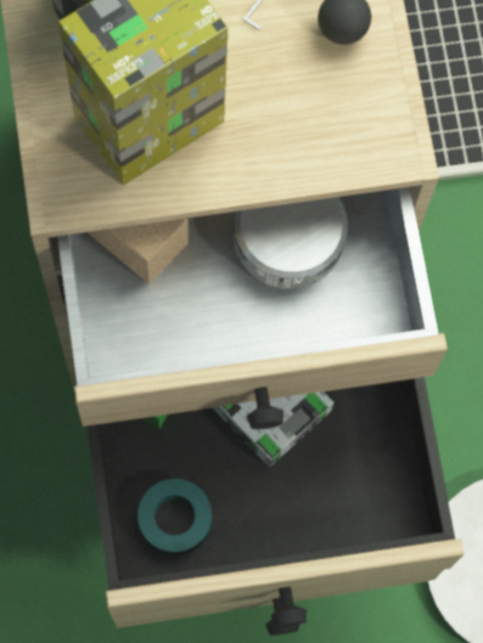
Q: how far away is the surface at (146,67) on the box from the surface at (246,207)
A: Approx. 180mm
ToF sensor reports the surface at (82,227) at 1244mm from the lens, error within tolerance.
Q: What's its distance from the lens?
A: 1244mm
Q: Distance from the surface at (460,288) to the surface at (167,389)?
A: Approx. 564mm
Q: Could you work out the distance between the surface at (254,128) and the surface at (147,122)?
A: Approx. 119mm
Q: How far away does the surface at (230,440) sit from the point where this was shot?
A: Approx. 1380mm
